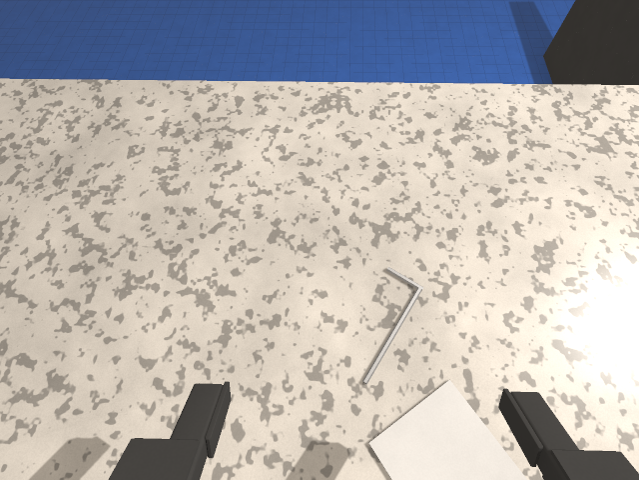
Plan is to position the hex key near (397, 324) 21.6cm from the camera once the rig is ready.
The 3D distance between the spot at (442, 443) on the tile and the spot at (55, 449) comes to 21cm.
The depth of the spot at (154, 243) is 25.3cm.
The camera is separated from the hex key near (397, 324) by 22cm.
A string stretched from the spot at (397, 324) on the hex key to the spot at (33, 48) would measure 217.7cm.
